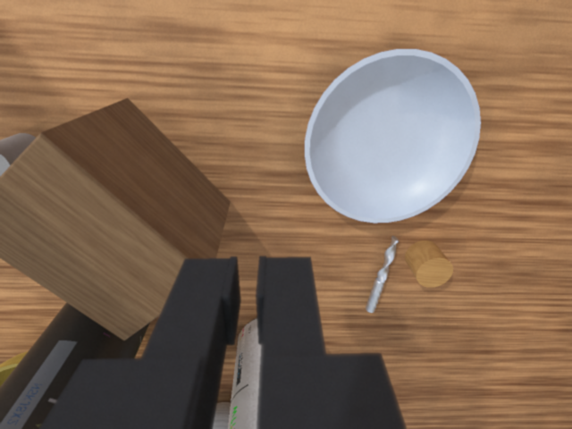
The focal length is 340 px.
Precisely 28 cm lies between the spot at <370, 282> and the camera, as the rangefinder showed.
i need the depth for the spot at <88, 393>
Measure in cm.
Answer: 6.3 cm
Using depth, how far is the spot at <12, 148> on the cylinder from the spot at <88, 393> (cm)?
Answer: 19.3 cm
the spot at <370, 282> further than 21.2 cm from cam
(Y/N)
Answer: Y
